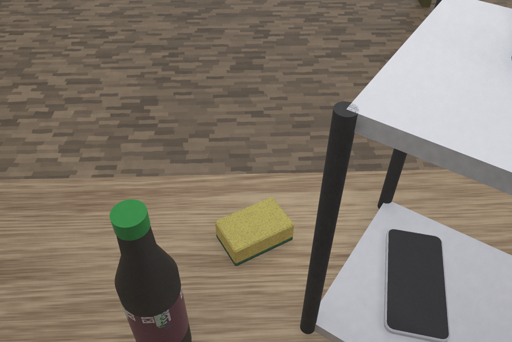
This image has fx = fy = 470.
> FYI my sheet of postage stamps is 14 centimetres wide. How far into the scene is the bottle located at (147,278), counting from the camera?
41.2 centimetres.
